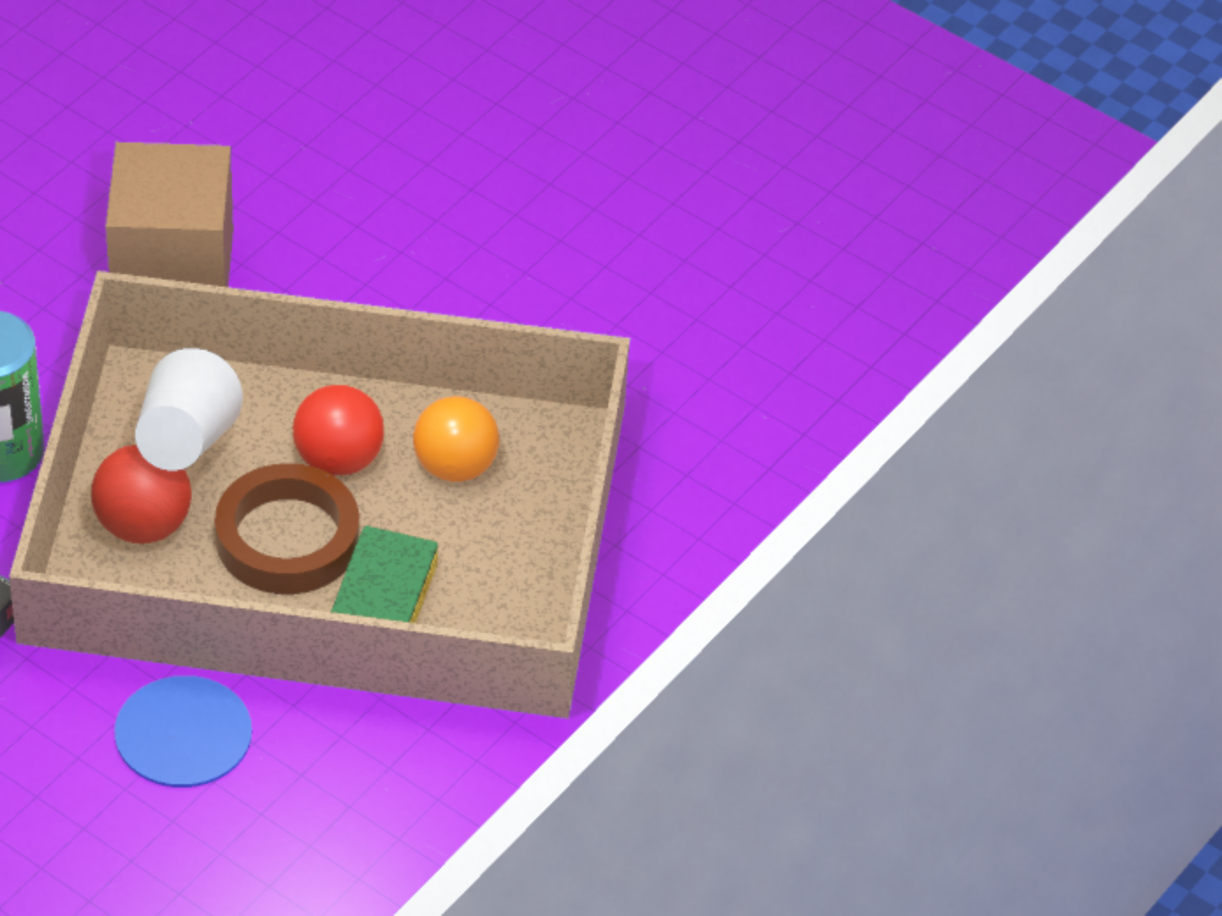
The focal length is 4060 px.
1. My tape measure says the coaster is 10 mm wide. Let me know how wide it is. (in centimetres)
10 mm can't be right. It looks like about 10cm.
